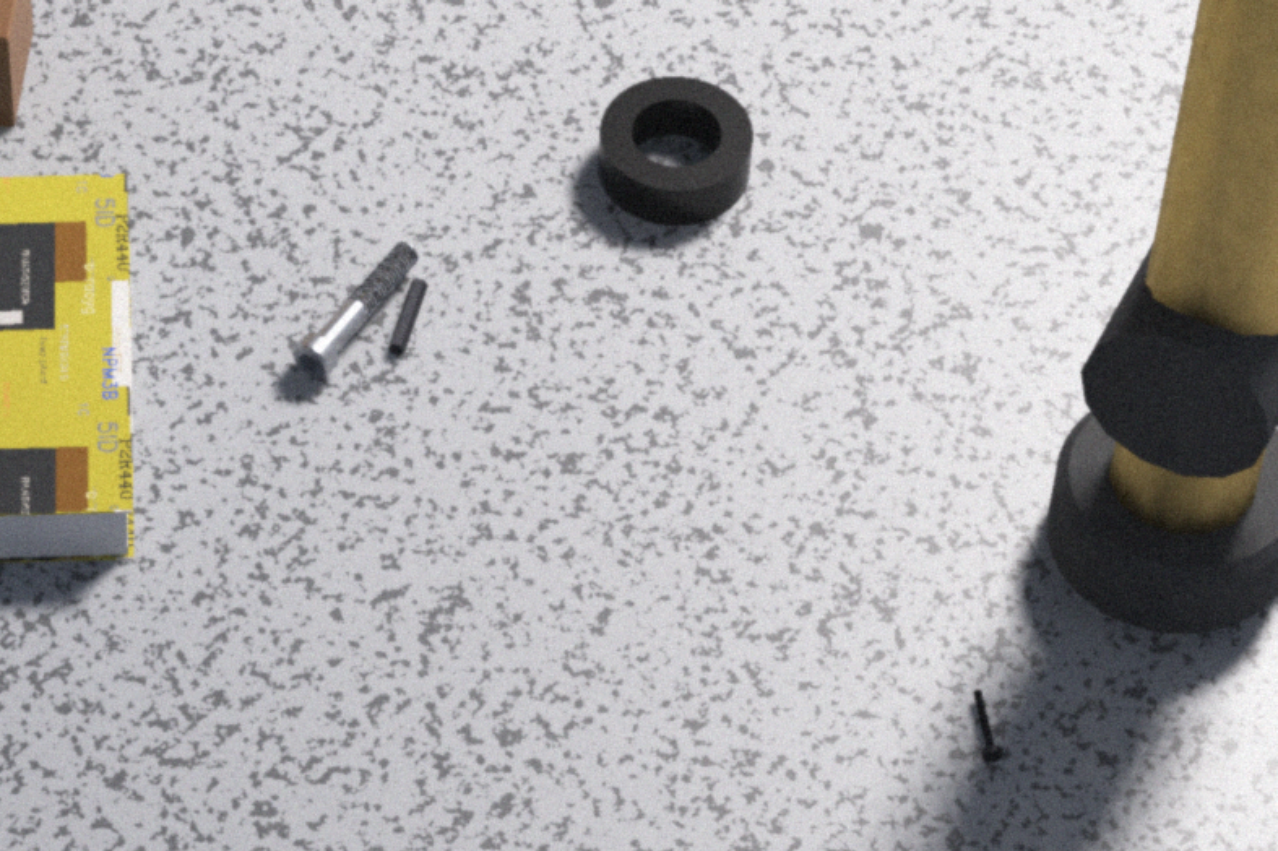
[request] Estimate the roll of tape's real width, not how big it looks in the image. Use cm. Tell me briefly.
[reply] 5 cm or so.
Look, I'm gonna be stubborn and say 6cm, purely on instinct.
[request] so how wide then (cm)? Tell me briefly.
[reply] My estimate is 5 cm.
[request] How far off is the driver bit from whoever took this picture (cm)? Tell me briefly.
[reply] Depth: 181 cm.
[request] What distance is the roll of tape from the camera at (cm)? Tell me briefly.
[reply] Roughly 182 cm from the viewpoint.
